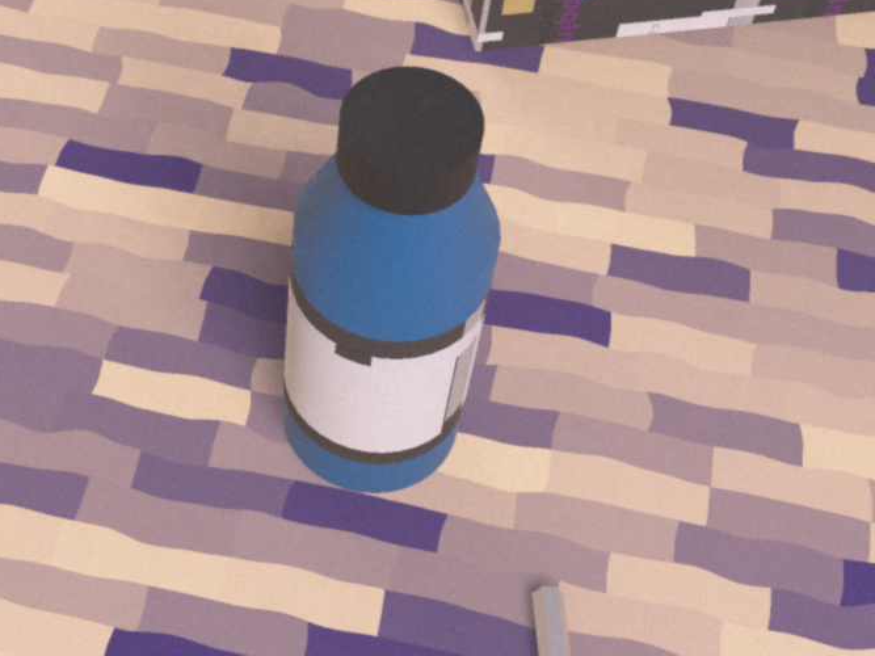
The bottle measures 4 centimetres across.
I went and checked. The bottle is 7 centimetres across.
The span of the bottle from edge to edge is 7 centimetres.
